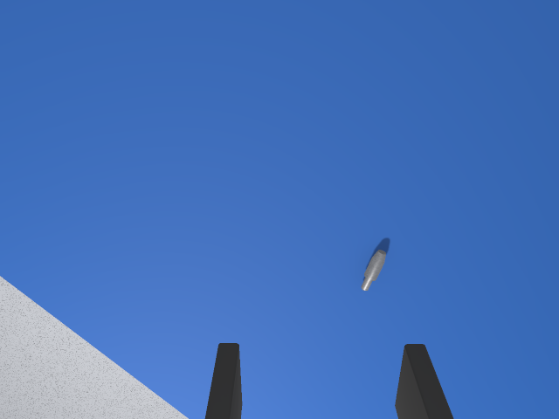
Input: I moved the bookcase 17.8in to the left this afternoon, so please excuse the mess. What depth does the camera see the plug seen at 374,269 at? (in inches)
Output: The distance between the lens and the plug seen at 374,269 is 12.4in.
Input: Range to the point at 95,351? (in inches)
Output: The point at 95,351 has a depth from the camera of 56.8in.
